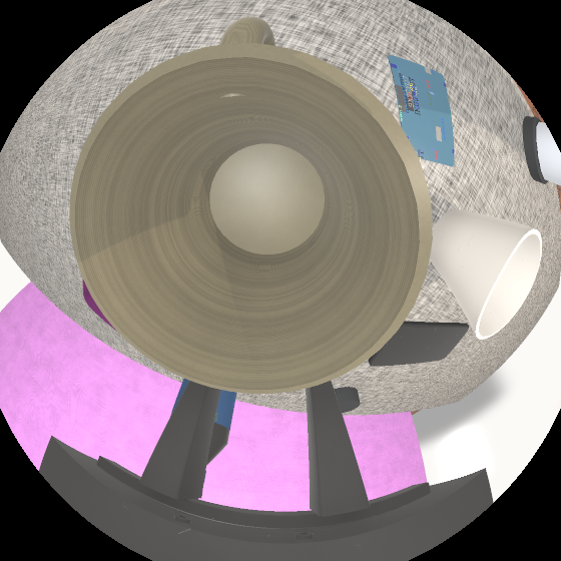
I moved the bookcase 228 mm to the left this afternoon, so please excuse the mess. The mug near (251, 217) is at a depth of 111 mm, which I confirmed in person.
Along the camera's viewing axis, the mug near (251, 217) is 111 mm out.
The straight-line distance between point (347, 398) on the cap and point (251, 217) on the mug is 243 mm.
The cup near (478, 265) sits 62 mm from the camera.
